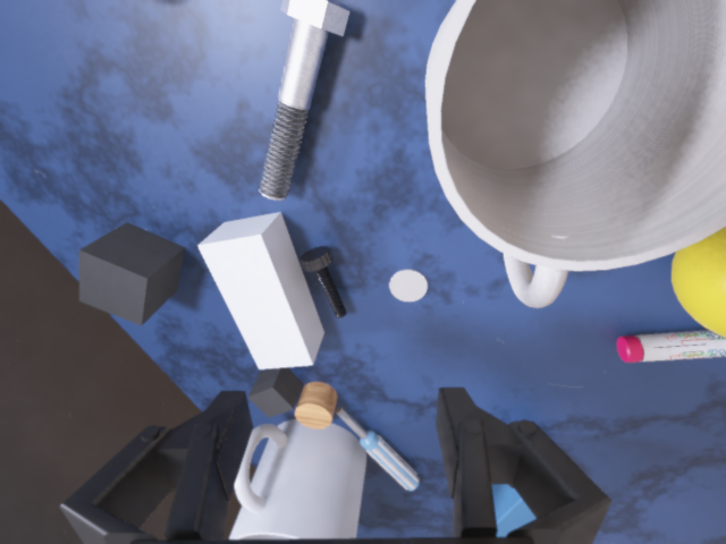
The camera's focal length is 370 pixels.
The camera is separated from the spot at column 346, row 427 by 32 cm.
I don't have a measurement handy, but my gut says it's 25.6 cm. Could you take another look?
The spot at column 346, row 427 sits 32 cm from the camera.
